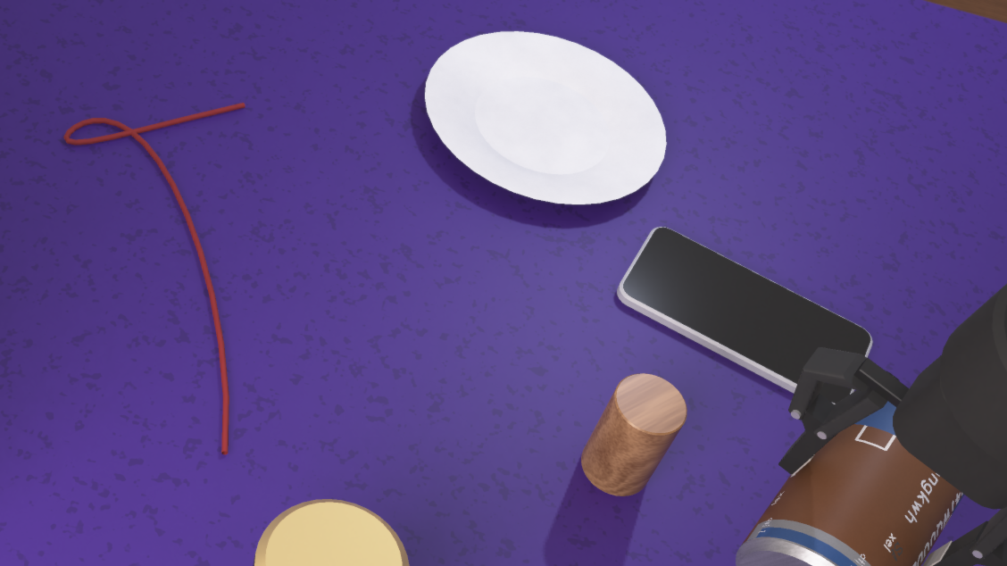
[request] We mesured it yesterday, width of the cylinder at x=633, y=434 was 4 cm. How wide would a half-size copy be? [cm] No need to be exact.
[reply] 2 cm.
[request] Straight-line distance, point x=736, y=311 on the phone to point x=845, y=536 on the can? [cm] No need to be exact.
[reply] 27 cm.
